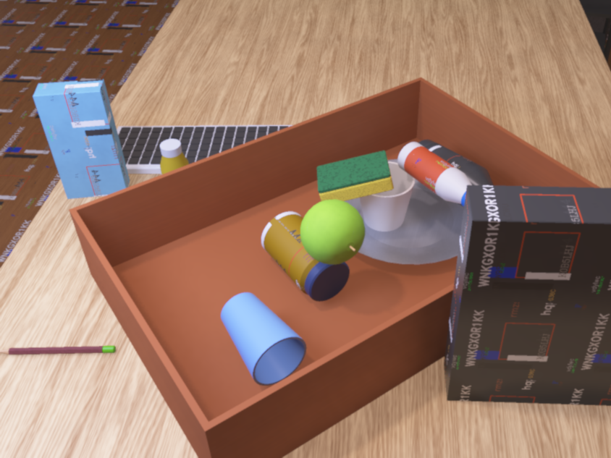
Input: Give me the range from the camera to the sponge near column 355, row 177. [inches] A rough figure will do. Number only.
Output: 38
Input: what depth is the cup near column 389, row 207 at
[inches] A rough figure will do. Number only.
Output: 39
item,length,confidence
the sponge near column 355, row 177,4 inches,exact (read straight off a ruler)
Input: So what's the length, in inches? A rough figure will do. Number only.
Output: 4
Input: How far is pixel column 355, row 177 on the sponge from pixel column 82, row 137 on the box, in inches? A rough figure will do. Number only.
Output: 16
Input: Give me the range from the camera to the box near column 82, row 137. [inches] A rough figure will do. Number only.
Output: 40
